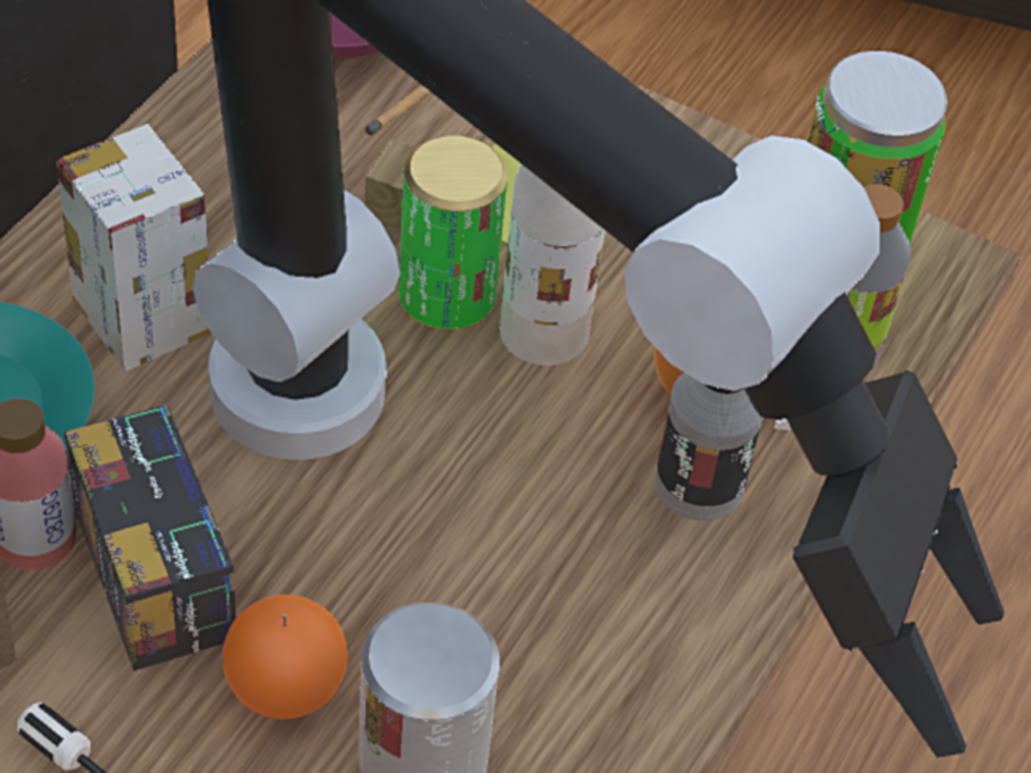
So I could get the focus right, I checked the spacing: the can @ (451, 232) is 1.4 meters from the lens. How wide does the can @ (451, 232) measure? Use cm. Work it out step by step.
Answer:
Distance ≈ 140.0 cm (your figure)
Opposite edges: (402, 230), (502, 235)
Span in the image = √((502 - 402)² + (235 - 230)²) = 100 px
Focal length ≈ 2220 px
Real span = distance × span in the image / focal length = 140.0 × 100 / 2220 = 6.3 cm
